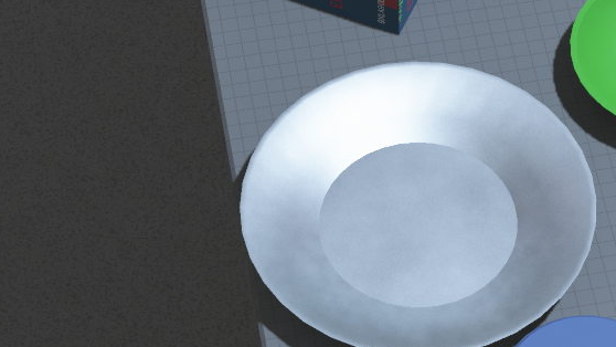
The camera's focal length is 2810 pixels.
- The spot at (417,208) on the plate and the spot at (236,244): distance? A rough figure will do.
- 0.9 metres
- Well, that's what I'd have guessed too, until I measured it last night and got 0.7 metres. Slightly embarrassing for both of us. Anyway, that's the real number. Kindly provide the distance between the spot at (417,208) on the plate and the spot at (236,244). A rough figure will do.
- 0.7 metres
